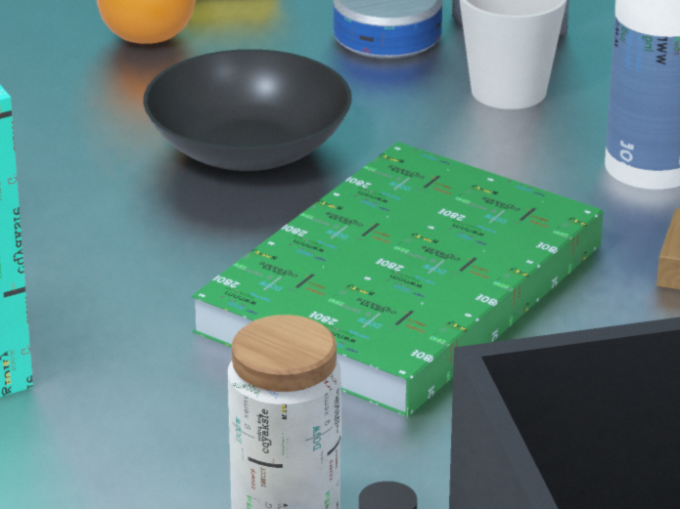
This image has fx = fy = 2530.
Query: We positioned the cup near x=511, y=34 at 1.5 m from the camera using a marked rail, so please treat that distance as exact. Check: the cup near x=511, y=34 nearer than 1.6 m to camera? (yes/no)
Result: Yes
